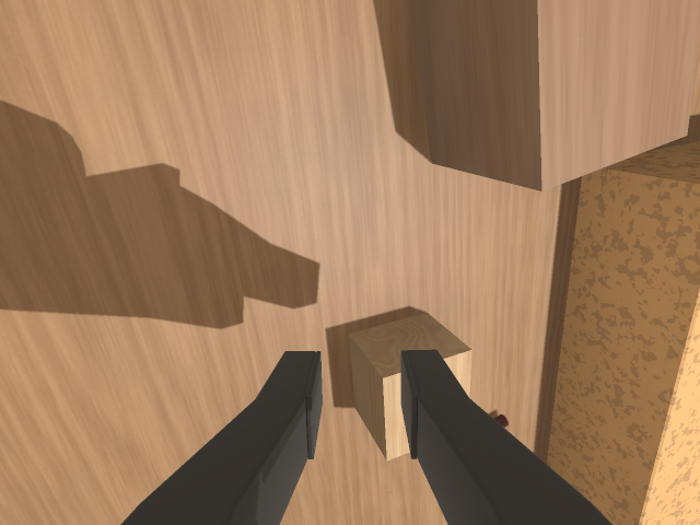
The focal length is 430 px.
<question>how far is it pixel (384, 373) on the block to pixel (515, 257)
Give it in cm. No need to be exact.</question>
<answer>Estimated: 8 cm.</answer>
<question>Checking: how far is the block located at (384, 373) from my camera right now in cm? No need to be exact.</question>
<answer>Maybe 14 cm.</answer>
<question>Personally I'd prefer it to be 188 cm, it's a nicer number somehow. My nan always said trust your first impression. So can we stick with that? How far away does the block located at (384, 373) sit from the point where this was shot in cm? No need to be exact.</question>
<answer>Maybe 14 cm.</answer>
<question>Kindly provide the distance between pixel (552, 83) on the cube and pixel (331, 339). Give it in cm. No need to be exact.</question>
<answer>Around 11 cm.</answer>
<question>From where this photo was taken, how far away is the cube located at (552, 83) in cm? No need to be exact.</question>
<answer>It's about 10 cm away.</answer>
